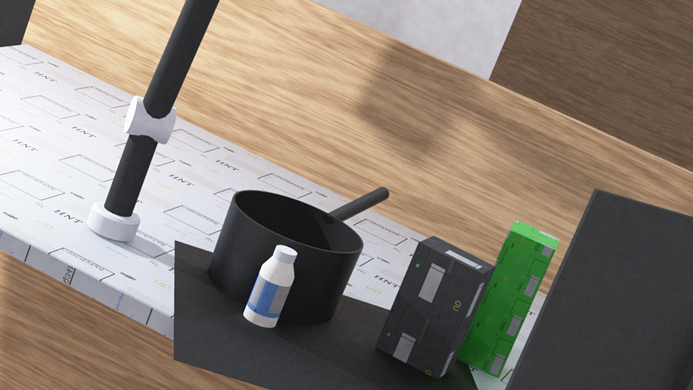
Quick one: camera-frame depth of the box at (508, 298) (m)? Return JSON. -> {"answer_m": 2.35}
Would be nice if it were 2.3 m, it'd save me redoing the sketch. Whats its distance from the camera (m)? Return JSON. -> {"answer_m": 2.35}
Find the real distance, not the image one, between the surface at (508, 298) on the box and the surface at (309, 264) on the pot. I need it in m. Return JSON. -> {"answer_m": 0.31}
